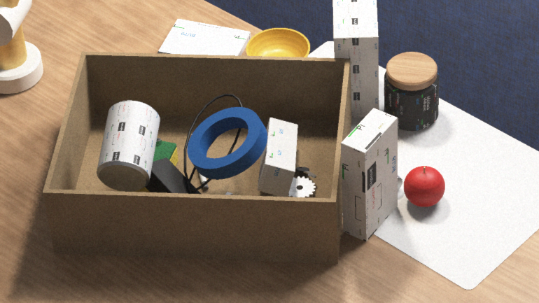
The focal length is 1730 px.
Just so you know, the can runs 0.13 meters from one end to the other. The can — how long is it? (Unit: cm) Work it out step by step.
Real size = 13.0 cm (from the question)
So the length is 13.0 cm.
